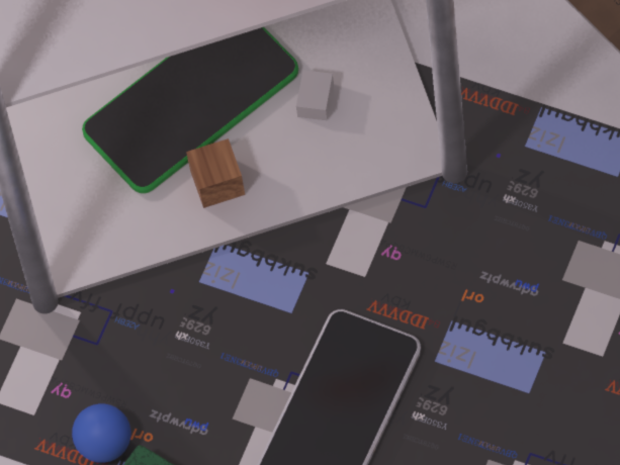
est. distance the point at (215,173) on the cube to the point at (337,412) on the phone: 0.19 metres
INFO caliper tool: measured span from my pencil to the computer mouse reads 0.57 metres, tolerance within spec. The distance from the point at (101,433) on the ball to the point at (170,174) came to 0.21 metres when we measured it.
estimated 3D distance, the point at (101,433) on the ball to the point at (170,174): 0.21 metres
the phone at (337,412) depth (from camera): 3.2 metres
